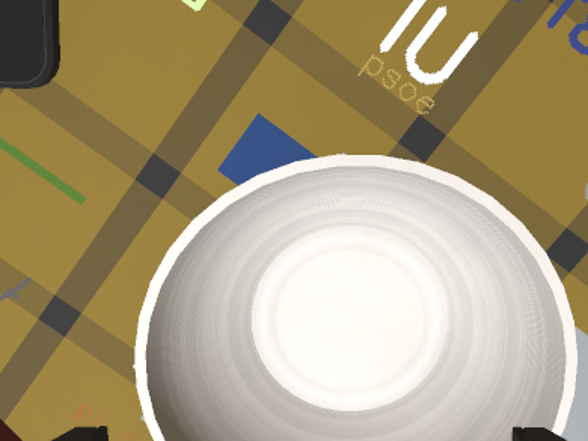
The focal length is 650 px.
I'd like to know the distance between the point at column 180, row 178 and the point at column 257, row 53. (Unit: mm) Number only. 46
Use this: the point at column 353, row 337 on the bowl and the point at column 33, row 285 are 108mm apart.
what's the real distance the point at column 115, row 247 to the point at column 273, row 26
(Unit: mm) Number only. 88
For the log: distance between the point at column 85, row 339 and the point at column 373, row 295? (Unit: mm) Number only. 99
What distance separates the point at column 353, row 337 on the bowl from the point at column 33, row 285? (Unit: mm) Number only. 108
